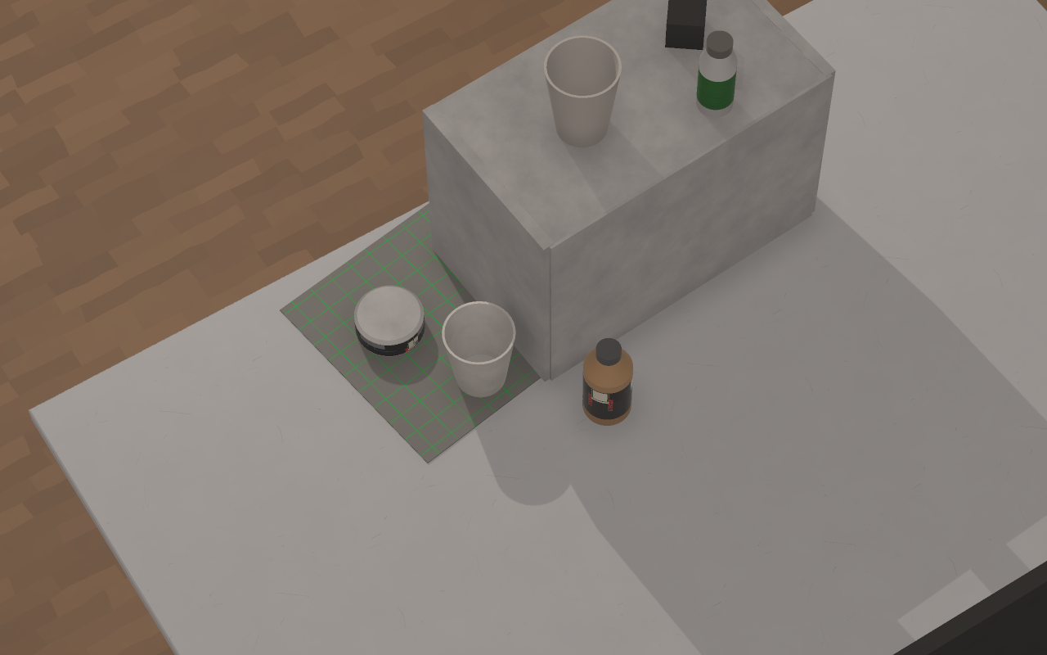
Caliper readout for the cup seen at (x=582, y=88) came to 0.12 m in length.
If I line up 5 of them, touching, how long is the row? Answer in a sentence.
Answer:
Going by the figure you gave, it's 0.6 m.
